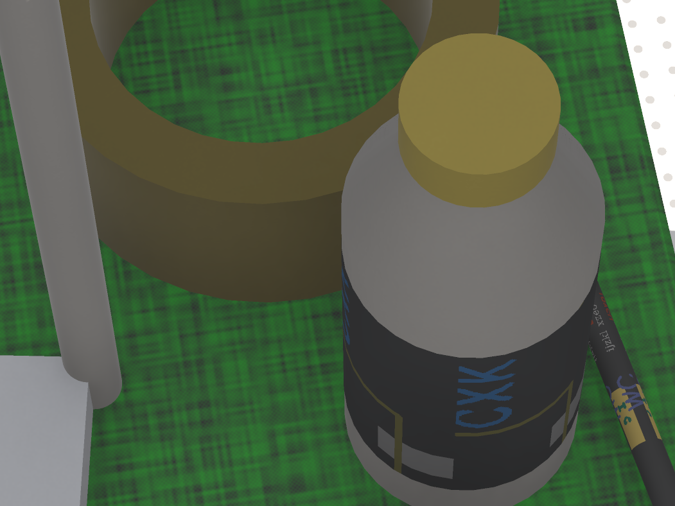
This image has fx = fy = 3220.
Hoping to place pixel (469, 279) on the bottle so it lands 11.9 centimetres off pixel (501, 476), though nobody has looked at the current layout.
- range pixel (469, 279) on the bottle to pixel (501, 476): 8.8 centimetres
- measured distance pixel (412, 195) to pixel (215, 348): 12.8 centimetres
